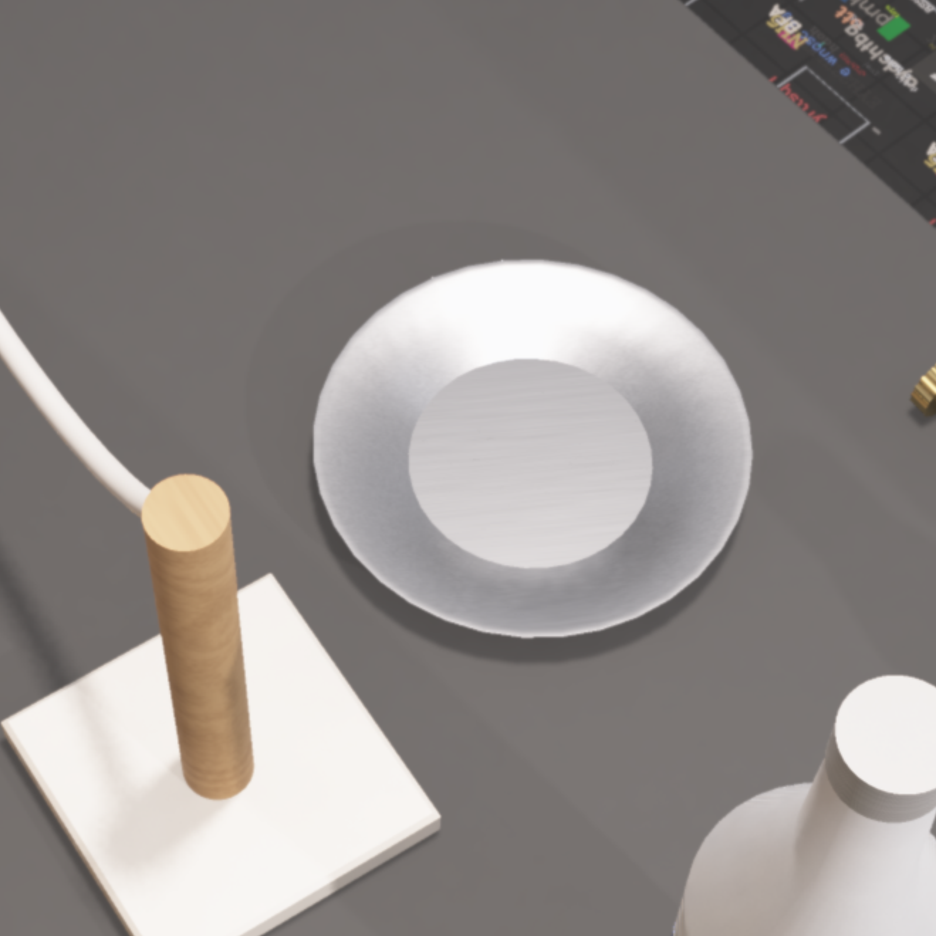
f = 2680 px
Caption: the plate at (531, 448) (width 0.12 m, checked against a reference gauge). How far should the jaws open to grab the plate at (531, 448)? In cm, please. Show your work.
True size = 12.0 cm (given)
There's nothing to calculate: the width is 12.0 cm.
